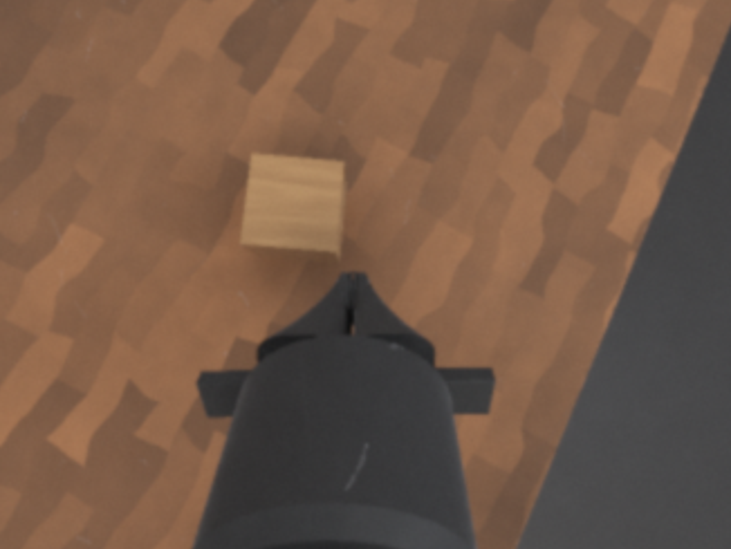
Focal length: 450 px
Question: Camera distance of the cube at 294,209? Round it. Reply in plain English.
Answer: The range from the camera to the cube at 294,209 is 18 centimeters.

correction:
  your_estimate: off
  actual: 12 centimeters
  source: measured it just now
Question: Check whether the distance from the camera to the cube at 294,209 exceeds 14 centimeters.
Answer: no

